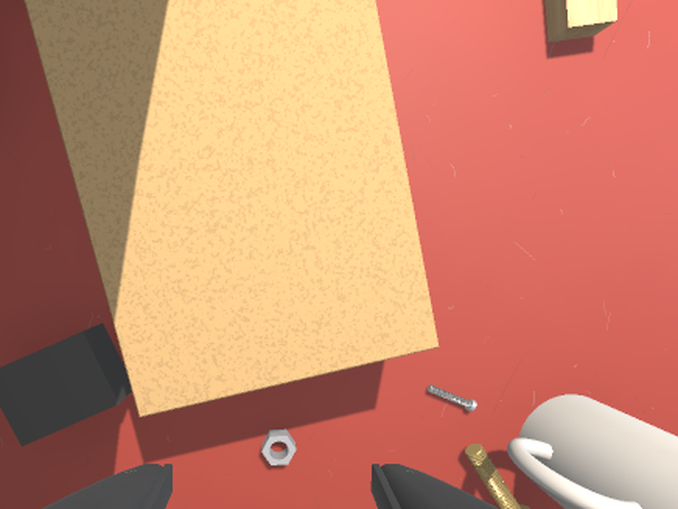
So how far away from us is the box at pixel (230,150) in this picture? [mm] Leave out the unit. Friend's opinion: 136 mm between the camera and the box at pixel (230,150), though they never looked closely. 181
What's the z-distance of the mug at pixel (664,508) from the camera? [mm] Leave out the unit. 192
